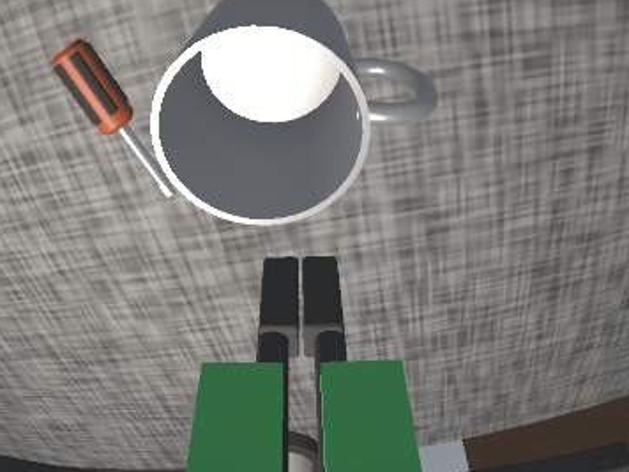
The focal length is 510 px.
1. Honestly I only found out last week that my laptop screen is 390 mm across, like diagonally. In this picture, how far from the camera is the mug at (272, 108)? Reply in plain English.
The range from the camera to the mug at (272, 108) is 284 mm.
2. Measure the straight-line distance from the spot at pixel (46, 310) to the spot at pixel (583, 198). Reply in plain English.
From the spot at pixel (46, 310) to the spot at pixel (583, 198) it is 436 mm.
